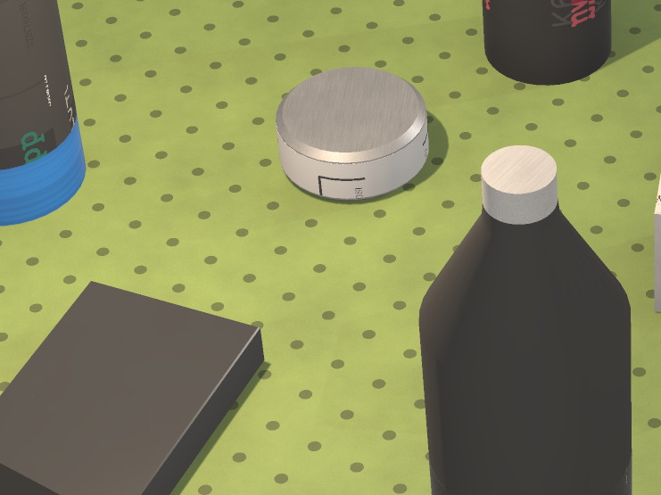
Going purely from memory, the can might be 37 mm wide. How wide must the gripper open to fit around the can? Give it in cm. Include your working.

Distance ≈ 157.2 cm
Edges: (277, 141), (426, 126)
Size in pixels = √((426 − 277)² + (141 − 126)²) = 150 px
Focal length ≈ 2810 px
Physical size = distance × size in pixels / focal length = 157.2 × 150 / 2810 = 8.4 cm
